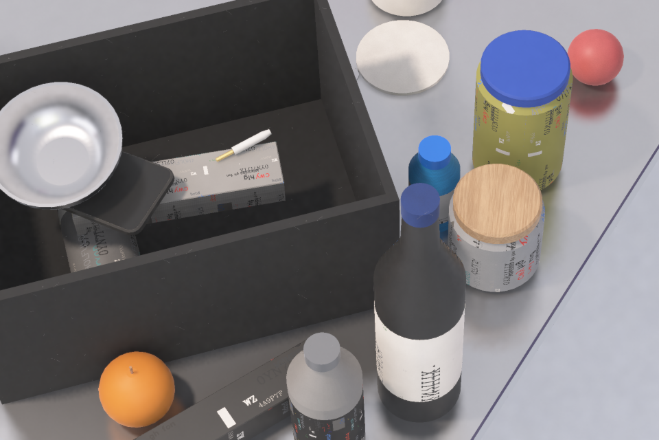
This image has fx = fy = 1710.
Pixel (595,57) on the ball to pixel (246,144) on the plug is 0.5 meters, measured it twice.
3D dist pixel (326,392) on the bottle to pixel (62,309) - 0.3 meters
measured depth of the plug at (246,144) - 2.1 meters
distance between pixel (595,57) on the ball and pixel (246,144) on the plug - 0.5 meters
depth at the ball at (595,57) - 2.3 meters
